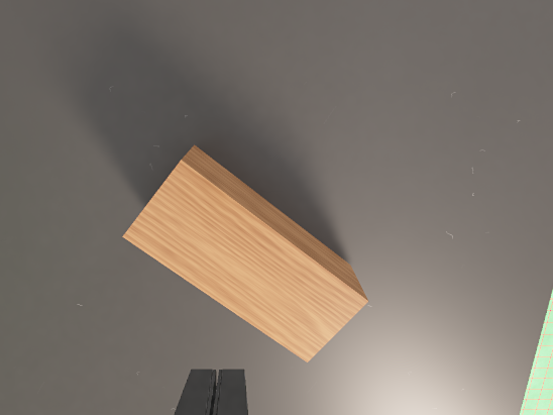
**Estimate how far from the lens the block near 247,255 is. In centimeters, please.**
17.4 cm

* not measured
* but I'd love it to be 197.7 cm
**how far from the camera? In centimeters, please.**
17.4 cm

